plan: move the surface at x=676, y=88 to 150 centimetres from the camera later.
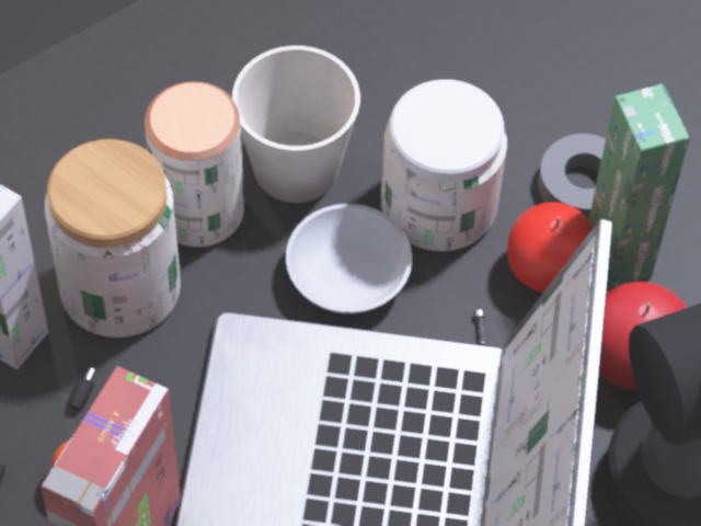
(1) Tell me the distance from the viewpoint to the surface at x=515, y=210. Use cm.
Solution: 162 centimetres
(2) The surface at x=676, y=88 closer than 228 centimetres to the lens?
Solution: Yes
